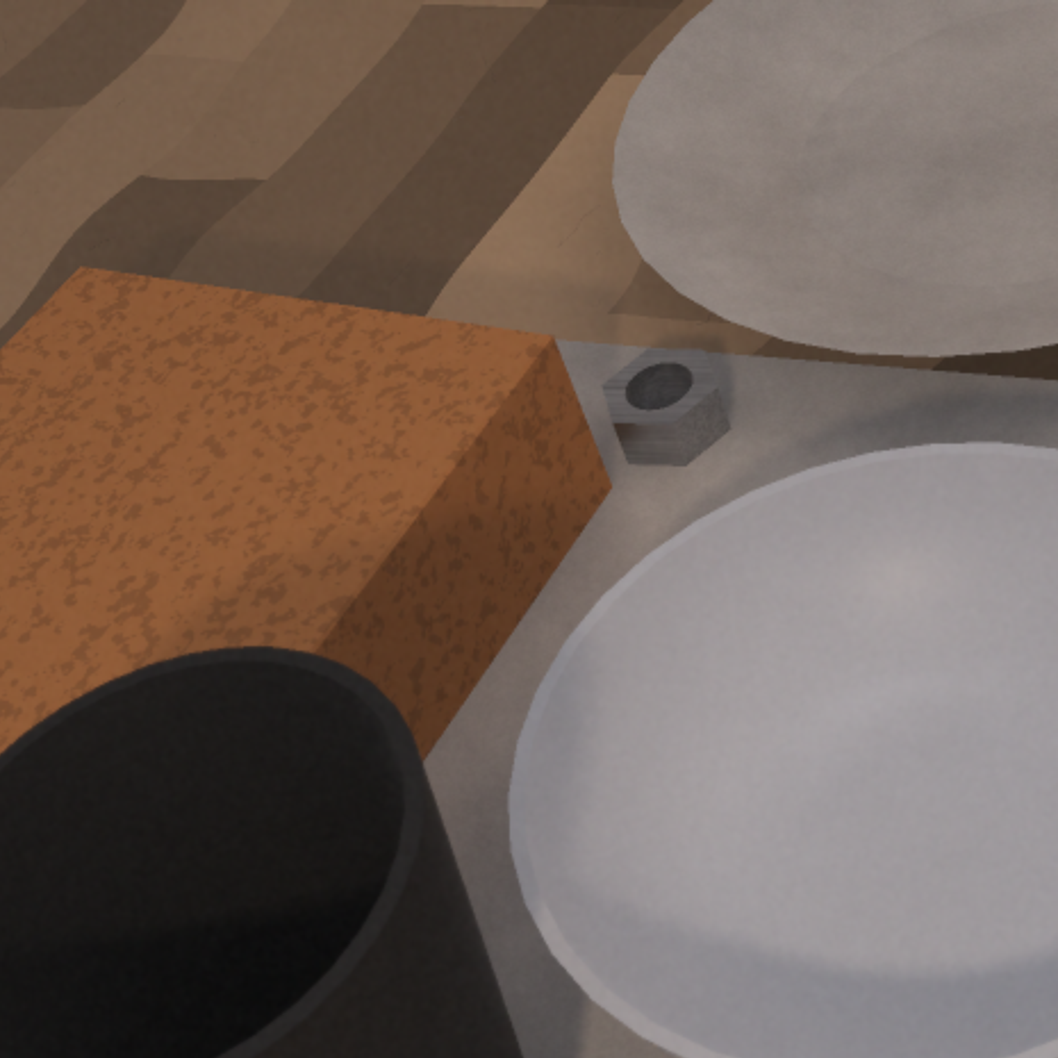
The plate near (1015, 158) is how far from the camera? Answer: Measured from the camera, the plate near (1015, 158) is 21.4 in away.
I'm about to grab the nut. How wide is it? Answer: Measured across, the nut comes to 1 in.
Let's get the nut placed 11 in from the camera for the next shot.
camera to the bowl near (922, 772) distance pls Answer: The depth of the bowl near (922, 772) is 16.2 in.
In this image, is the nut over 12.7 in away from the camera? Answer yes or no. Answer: yes
